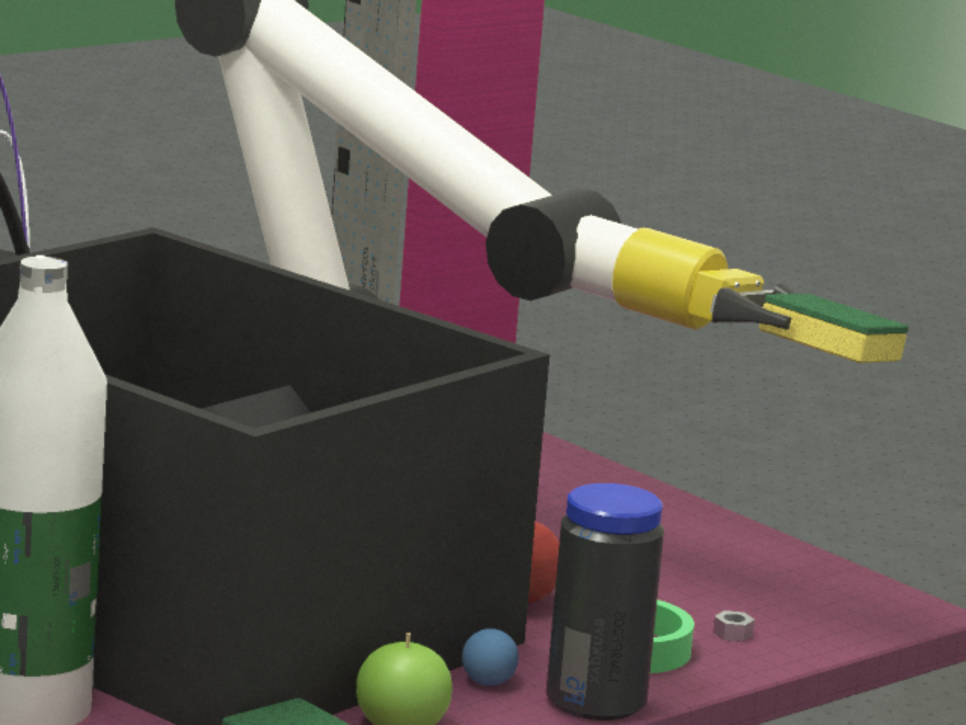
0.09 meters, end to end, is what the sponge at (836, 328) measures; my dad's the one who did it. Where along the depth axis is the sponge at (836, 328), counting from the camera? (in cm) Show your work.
True span = 9.0 cm (given)
Edges: (764, 306), (902, 350)
Span in the image = √((902 − 764)² + (350 − 306)²) = 145 px
Focal length ≈ 3400 px
Depth = focal length × true span ÷ span in the image = 3400 × 9.0 ÷ 145 = 211.0 cm
